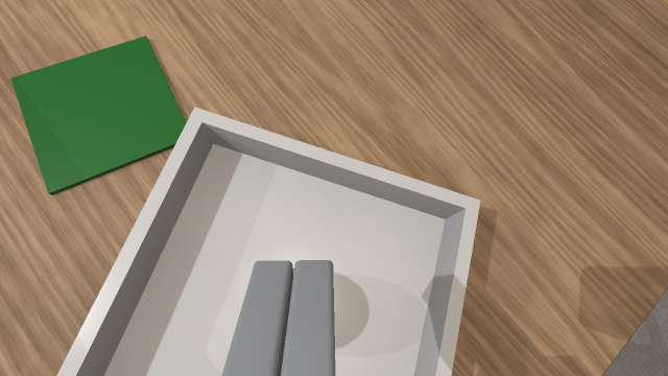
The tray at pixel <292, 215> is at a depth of 212 mm.
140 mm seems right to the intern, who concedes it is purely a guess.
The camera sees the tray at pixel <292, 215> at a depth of 212 mm.
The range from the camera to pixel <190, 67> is 239 mm.
